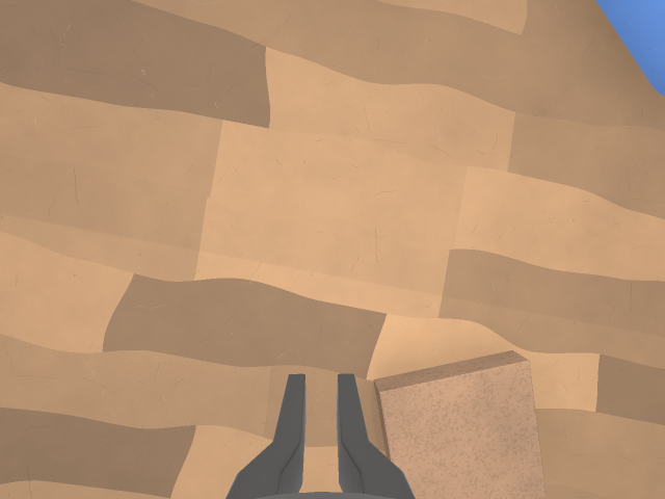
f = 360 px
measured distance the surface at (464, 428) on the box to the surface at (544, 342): 3.5 in
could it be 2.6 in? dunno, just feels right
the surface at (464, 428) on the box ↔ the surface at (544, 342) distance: 3.5 in
